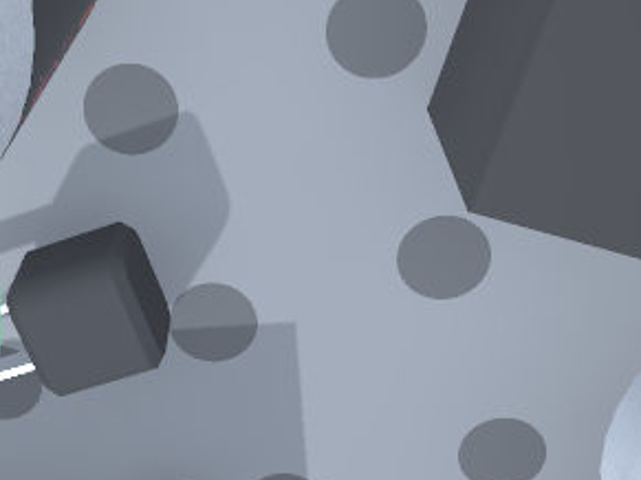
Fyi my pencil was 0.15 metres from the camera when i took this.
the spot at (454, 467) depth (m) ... 0.243
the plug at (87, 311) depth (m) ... 0.2
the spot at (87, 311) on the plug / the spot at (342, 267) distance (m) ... 0.051
